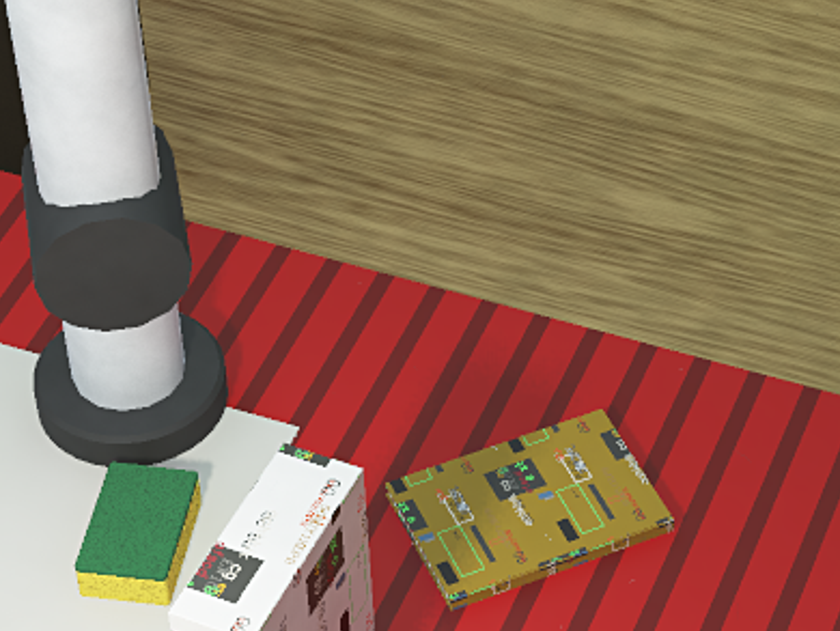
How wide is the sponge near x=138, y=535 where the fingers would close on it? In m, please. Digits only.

0.07

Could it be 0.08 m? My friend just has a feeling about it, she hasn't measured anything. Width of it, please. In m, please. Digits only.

0.07

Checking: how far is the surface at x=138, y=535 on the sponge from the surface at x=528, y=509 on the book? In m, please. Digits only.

0.28

